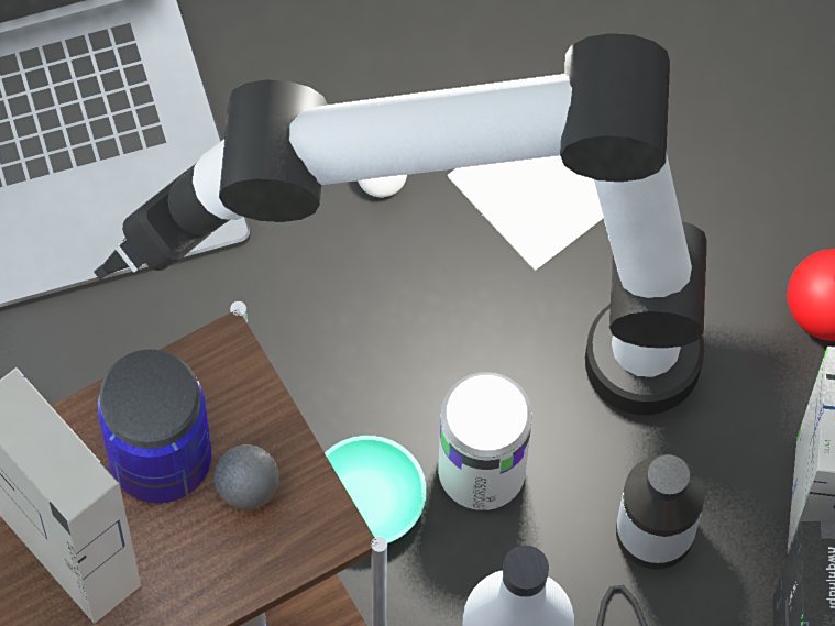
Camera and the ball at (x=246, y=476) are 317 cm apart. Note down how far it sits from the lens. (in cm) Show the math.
Distance = 317.0 cm (as stated)
Answer: 317.0 cm
